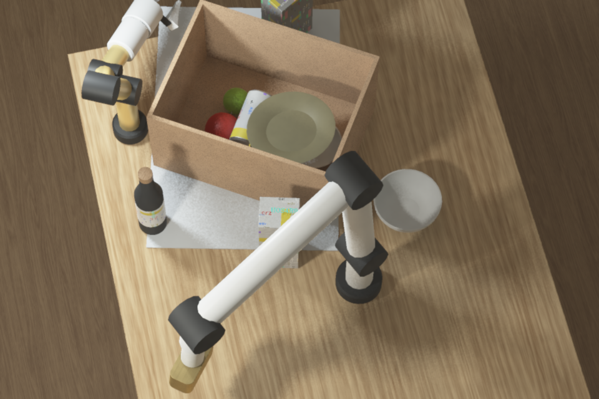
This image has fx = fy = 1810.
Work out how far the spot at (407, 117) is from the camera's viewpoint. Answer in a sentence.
The camera is 3.95 metres from the spot at (407, 117).
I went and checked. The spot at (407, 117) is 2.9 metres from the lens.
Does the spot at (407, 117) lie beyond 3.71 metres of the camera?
No.
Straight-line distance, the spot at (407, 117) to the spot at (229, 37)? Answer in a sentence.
It comes to 0.31 metres.
